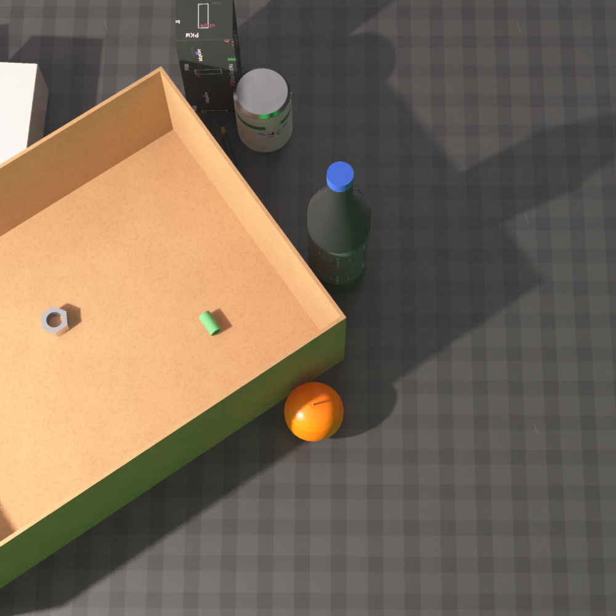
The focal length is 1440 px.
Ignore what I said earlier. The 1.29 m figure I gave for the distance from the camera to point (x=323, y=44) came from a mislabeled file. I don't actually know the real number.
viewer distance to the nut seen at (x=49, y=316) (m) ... 1.86
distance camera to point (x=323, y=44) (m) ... 1.99
